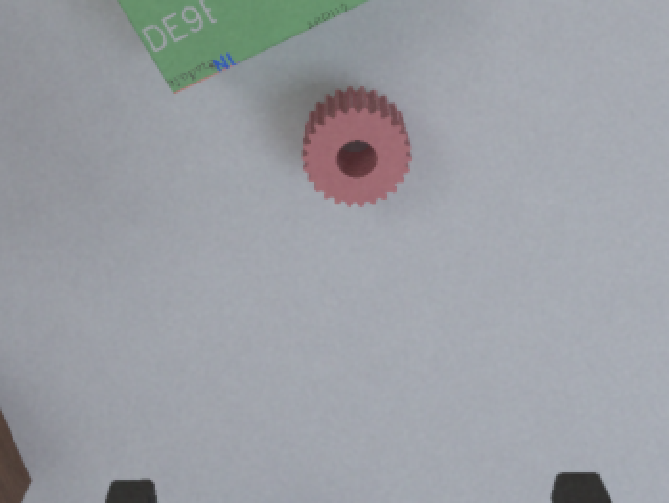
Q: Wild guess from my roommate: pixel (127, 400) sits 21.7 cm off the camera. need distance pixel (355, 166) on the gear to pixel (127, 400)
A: About 14.3 cm.
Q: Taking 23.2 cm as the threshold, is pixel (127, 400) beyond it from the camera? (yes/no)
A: Yes.
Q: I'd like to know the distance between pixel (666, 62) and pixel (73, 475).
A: Just about 28.2 cm.
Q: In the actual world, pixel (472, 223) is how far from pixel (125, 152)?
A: 12 cm or so.
